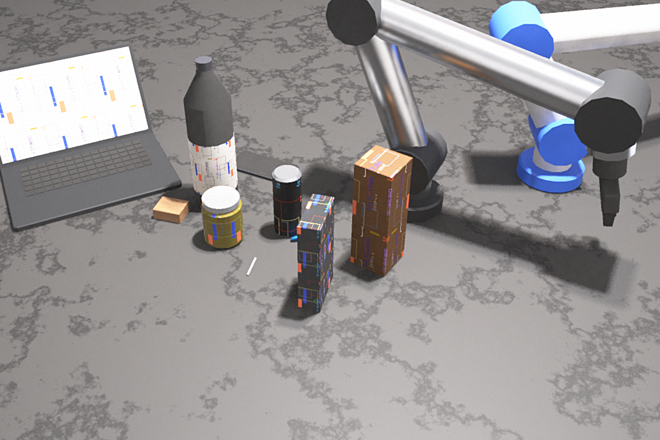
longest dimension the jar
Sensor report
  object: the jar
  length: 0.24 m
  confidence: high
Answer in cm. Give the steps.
Physical size = 24.0 cm (from the question)
So the length is 24.0 cm.
